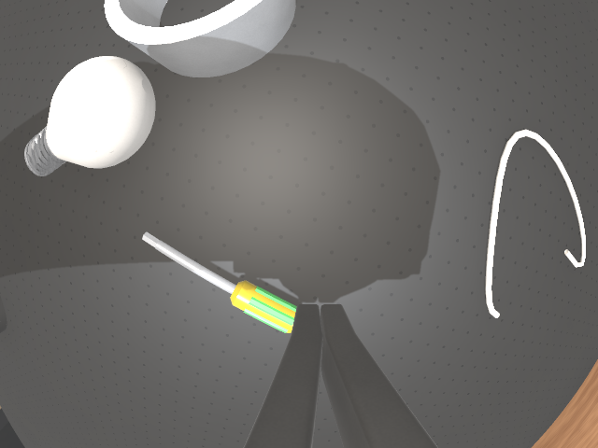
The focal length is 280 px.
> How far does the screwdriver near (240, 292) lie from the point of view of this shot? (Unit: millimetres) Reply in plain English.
Estimated at 140 mm.
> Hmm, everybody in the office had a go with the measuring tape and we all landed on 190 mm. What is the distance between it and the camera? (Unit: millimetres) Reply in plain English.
That's 190 mm.
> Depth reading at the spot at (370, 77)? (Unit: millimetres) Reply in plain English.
It's 180 mm away.
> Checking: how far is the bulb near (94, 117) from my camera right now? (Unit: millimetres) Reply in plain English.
119 mm.
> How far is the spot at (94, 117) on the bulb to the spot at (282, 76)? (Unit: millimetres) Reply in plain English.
129 mm
